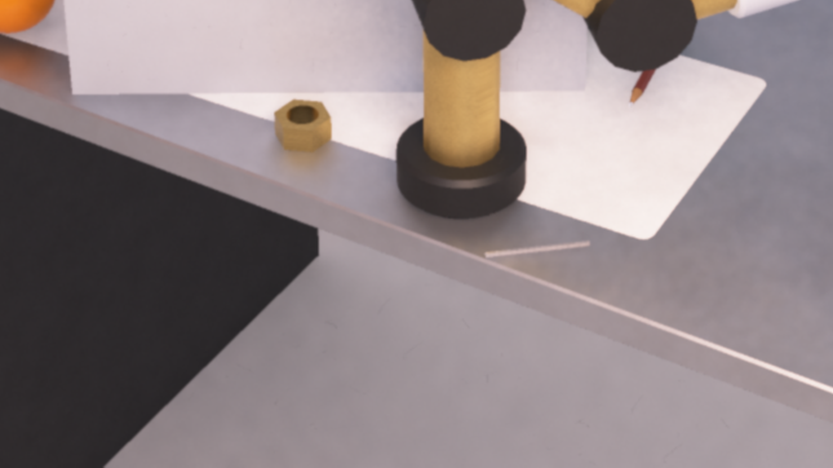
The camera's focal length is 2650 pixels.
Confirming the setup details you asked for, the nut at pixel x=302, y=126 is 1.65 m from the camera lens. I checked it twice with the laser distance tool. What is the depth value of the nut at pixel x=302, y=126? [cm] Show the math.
Depth = 165.0 cm (your figure)
No estimate is needed, so the answer is 165.0 cm.
